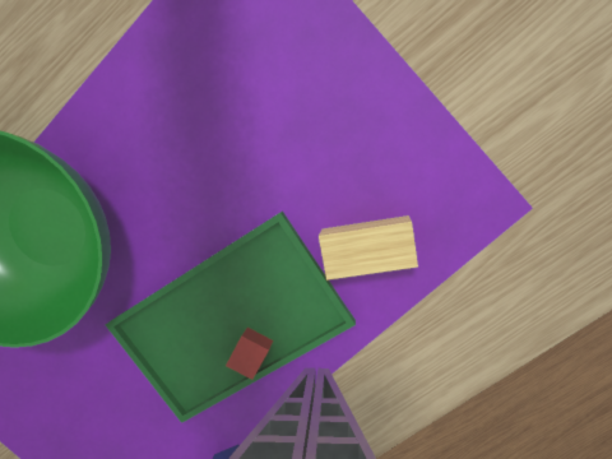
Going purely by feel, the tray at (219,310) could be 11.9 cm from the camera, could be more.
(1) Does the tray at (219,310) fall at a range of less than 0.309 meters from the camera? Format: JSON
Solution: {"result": false}
